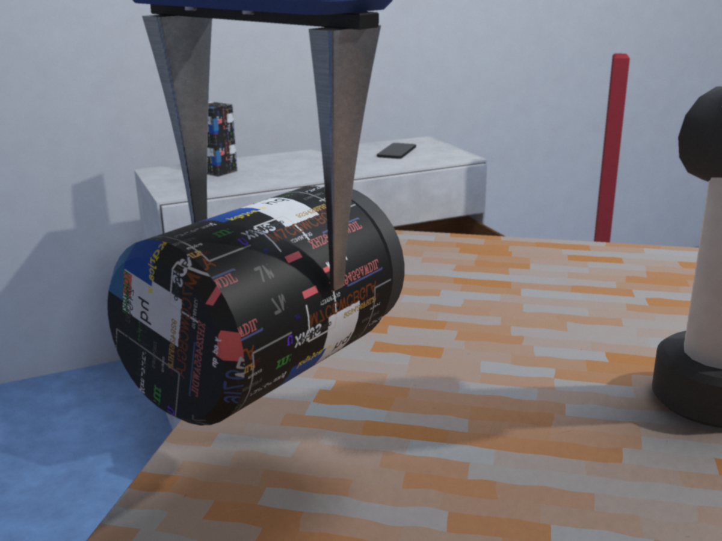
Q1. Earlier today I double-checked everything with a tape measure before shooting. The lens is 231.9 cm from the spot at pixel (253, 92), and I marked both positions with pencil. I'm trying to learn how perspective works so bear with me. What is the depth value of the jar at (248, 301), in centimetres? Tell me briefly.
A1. The depth is 33.2 cm.

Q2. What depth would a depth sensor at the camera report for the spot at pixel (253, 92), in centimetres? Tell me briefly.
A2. It's 231.9 cm away.

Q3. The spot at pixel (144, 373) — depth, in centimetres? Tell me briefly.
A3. The depth is 36.5 cm.

